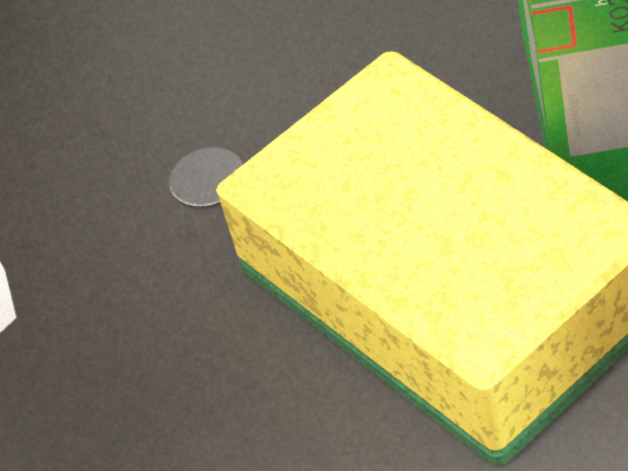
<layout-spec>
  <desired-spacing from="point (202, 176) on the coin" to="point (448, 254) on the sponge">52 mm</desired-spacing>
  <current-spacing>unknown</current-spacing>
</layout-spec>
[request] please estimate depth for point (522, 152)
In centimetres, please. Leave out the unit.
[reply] 54.5
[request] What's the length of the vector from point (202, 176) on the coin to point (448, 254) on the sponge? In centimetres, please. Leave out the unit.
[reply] 10.4
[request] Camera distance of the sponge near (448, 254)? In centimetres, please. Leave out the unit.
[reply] 52.8
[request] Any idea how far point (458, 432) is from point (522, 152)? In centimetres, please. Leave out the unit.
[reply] 7.5
